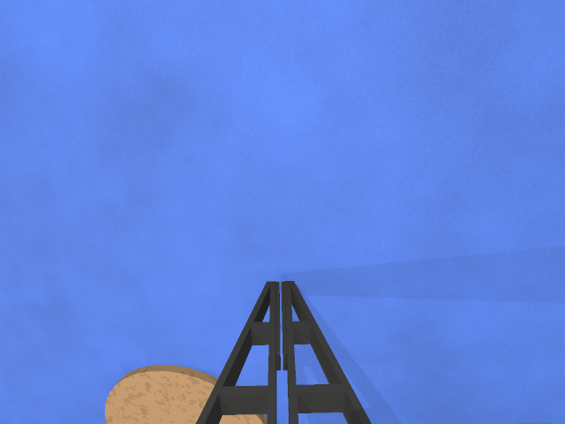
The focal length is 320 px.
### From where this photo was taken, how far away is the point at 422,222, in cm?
11.3

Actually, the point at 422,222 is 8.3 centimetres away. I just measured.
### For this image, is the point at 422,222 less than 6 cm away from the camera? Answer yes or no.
no

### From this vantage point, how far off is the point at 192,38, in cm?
7.8

